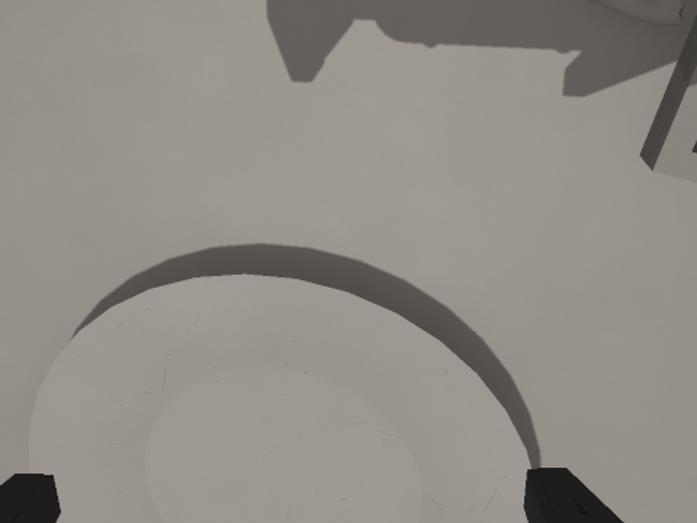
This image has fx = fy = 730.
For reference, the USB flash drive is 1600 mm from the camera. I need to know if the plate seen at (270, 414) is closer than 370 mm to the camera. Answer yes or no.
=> Yes.
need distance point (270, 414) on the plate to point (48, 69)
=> 135 mm.
